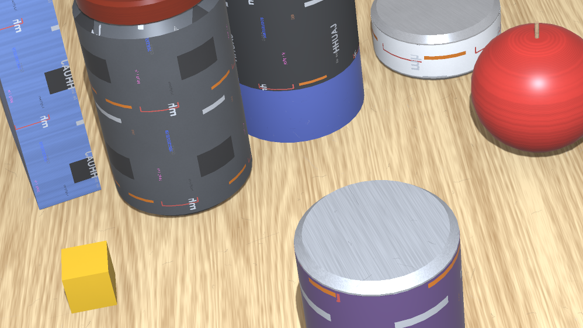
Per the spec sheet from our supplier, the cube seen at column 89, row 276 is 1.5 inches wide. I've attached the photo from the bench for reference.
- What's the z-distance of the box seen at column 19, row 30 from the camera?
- About 38.8 inches.
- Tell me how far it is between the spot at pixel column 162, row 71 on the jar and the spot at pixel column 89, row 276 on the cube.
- About 6.2 inches.
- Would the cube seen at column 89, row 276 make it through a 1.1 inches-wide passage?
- No.
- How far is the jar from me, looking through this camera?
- About 37.9 inches.
